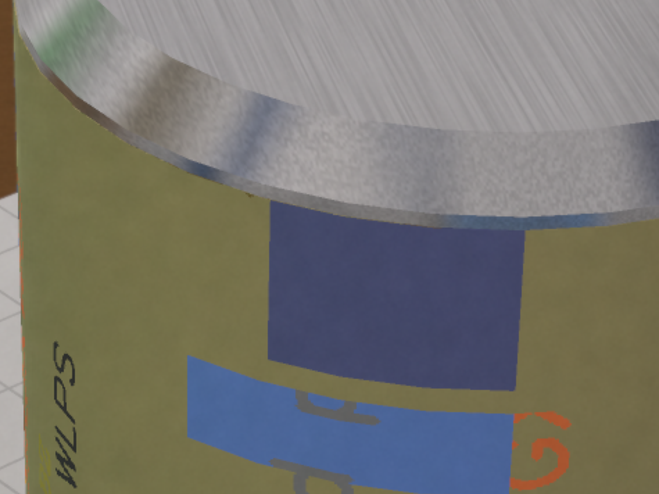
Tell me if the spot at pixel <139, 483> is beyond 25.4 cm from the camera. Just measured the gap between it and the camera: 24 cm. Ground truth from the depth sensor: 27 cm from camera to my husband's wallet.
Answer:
no
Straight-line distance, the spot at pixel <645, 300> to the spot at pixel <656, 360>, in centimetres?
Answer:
about 0.5 cm
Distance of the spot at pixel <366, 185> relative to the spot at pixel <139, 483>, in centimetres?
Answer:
about 3.2 cm
